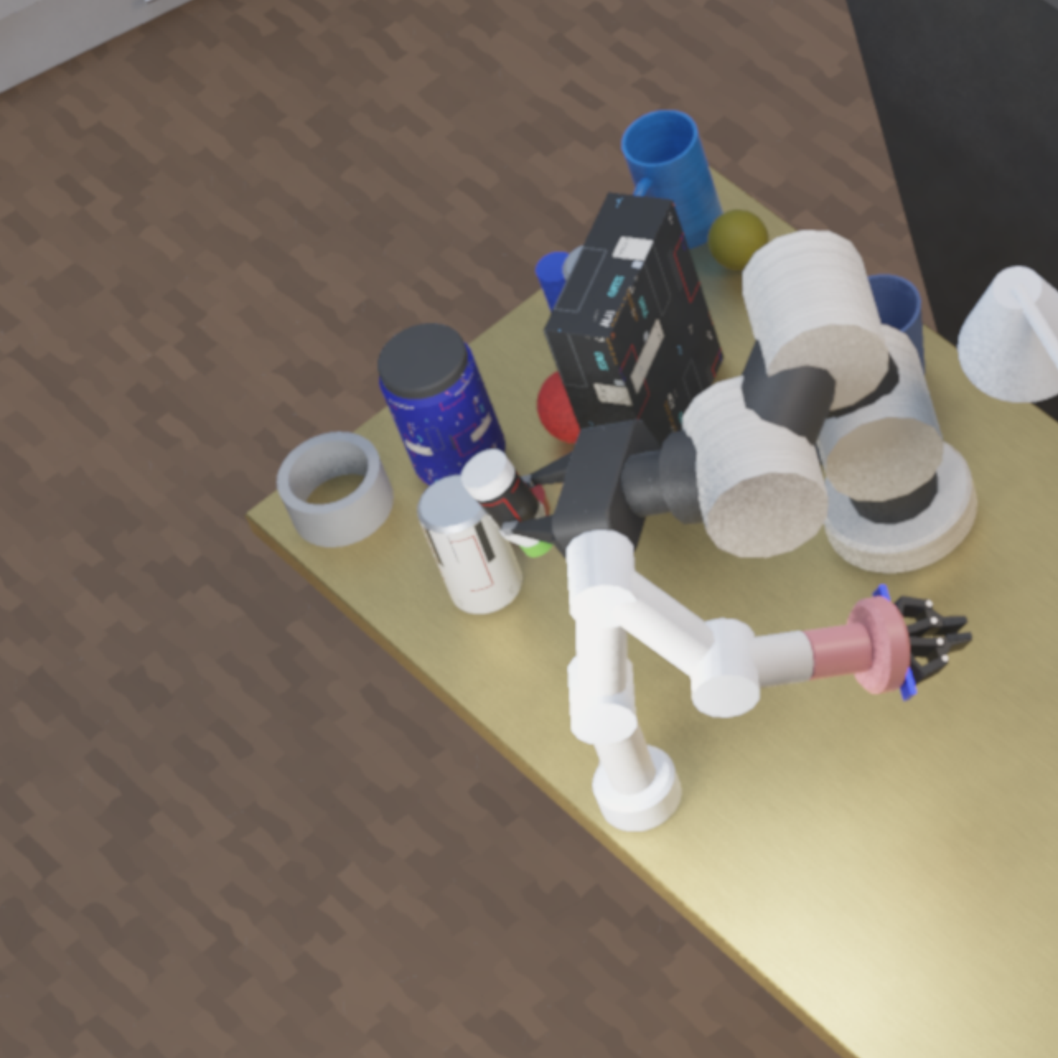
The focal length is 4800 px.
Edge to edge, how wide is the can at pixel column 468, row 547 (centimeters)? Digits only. 6
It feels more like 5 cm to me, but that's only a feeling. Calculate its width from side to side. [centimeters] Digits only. 6
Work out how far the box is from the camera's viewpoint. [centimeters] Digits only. 420
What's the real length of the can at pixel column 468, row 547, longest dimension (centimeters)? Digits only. 13
